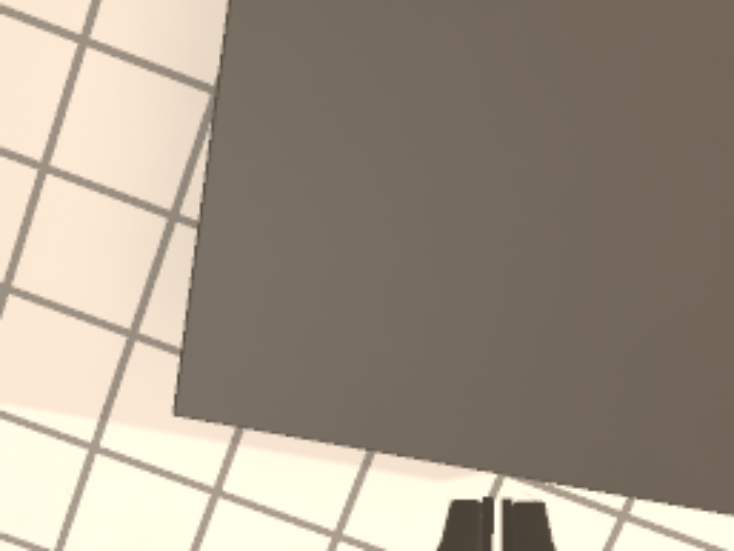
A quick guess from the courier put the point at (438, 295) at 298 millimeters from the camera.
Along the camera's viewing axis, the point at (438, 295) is 403 millimeters out.
